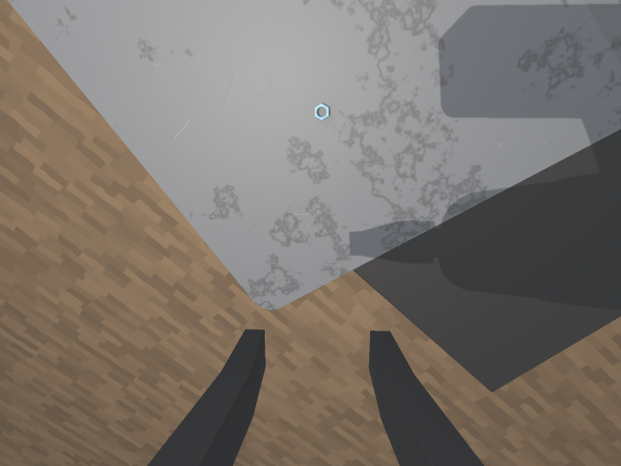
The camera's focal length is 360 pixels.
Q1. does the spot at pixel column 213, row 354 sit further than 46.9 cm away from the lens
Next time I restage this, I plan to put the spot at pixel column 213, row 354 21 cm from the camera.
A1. Yes

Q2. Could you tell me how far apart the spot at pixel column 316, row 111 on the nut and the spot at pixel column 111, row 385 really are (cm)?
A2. 142 cm

